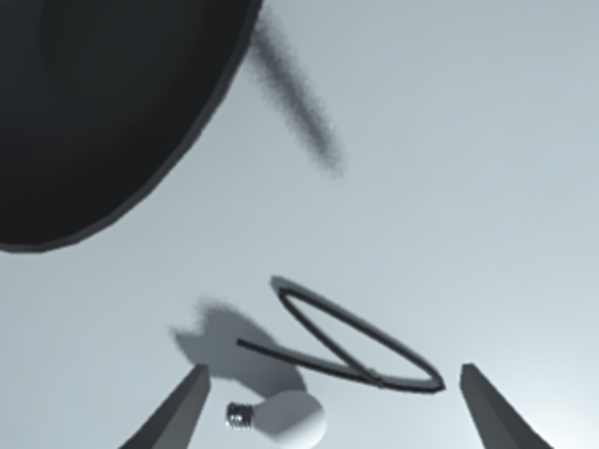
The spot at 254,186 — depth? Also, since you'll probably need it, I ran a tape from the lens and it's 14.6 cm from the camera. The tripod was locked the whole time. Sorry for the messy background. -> 14.6 cm.
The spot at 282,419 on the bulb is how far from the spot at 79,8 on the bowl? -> It comes to 17.5 cm.
